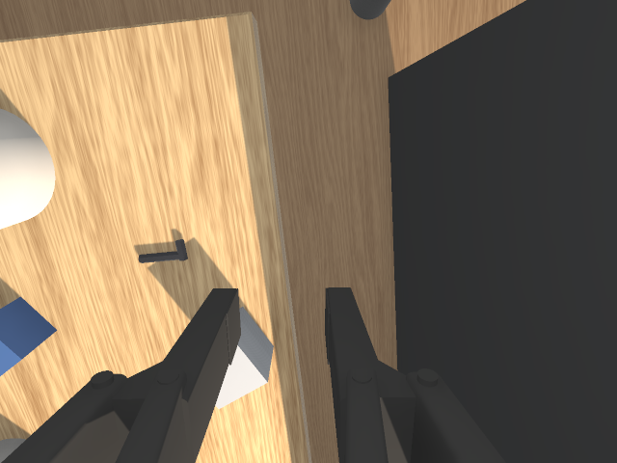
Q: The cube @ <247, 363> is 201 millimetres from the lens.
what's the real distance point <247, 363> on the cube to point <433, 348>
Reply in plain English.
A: Straight line: 424 millimetres.
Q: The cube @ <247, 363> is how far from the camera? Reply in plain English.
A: 201 millimetres.
